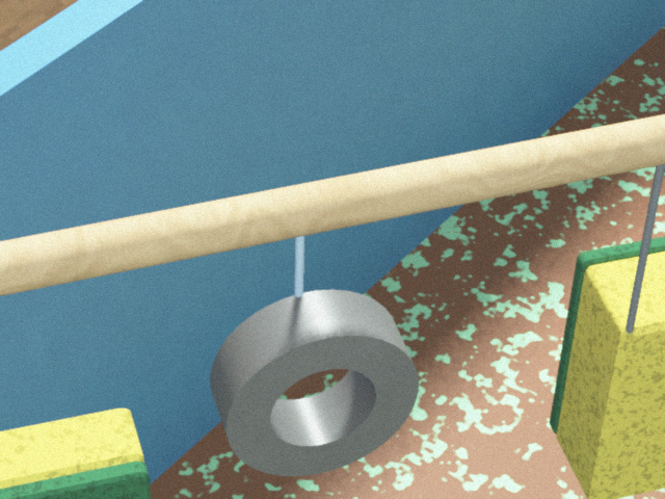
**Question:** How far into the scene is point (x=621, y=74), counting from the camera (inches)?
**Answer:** 48.5

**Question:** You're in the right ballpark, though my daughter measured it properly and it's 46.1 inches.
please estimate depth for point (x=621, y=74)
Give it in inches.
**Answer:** 46.1

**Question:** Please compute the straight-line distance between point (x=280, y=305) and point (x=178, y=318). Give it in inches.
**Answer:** 14.5

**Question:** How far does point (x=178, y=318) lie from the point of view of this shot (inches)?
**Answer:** 34.3

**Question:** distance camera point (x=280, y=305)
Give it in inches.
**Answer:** 20

